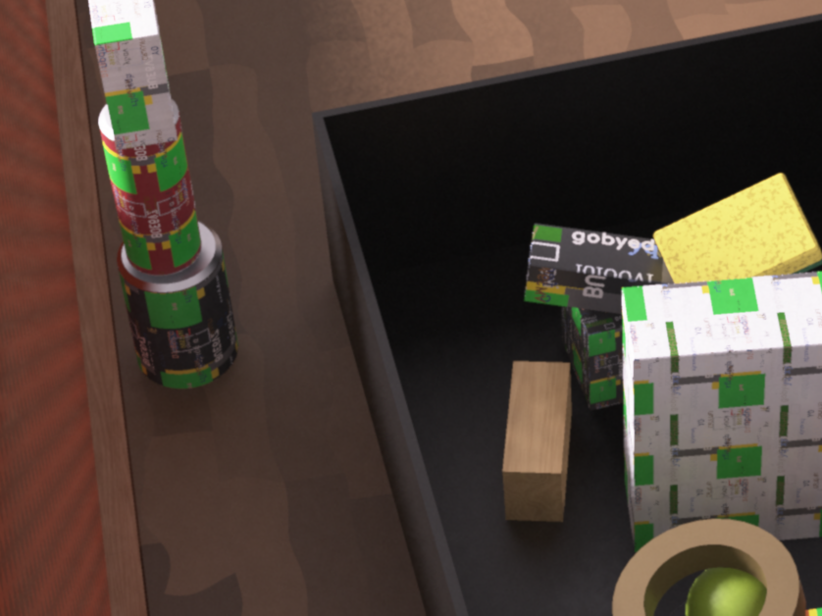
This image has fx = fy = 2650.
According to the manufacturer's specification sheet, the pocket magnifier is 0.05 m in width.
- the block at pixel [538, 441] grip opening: 0.04 m
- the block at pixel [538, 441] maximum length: 0.11 m
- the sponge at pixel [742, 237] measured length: 0.1 m
